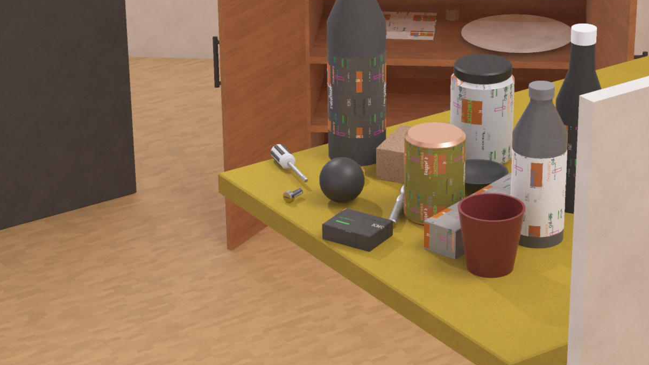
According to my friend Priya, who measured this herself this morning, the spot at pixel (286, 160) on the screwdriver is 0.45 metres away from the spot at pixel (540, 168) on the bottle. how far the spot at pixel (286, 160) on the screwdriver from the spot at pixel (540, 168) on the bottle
0.45 metres
